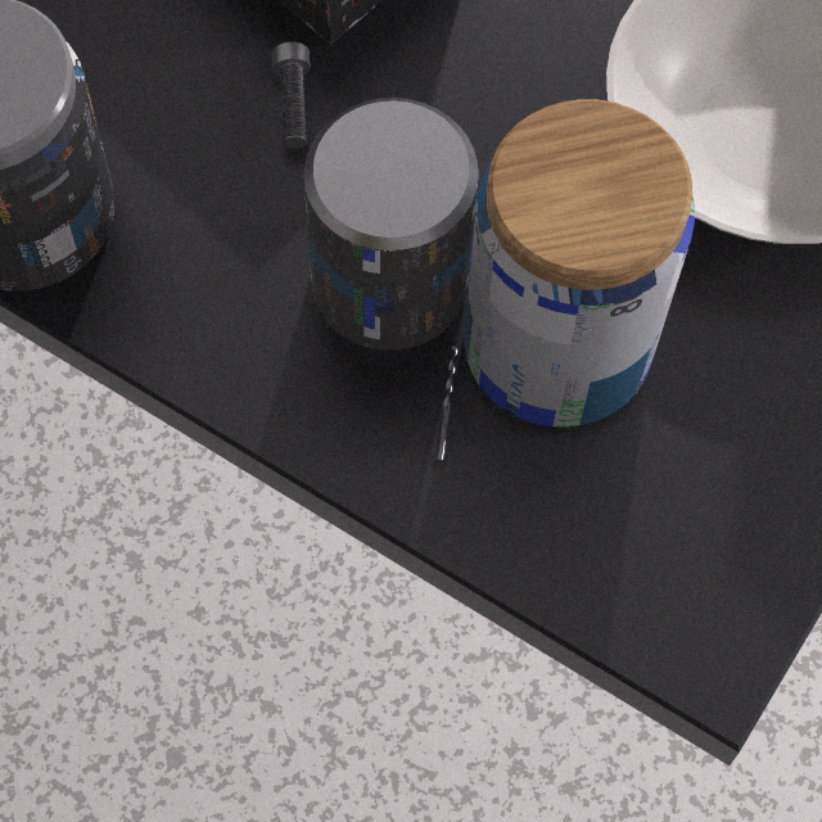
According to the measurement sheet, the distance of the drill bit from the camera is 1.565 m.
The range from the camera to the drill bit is 1.565 m.
